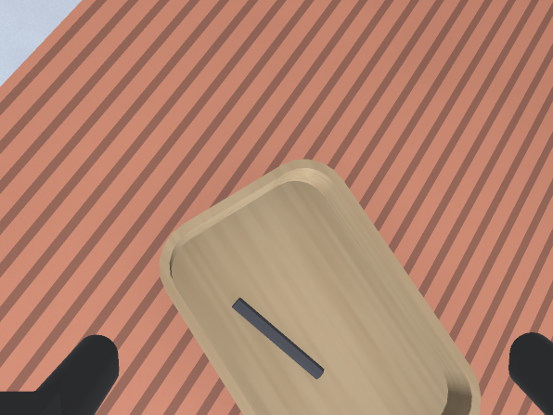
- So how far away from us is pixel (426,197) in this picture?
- That's 21.6 cm.
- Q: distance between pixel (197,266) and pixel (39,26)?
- Somewhere around 11.8 cm.
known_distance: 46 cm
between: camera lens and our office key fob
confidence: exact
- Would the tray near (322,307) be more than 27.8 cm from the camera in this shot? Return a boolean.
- False
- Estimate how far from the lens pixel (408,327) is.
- 19.8 cm, roughly.
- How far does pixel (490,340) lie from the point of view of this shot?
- About 20.6 cm from the camera.
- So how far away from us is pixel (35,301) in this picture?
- 18.1 cm or so.
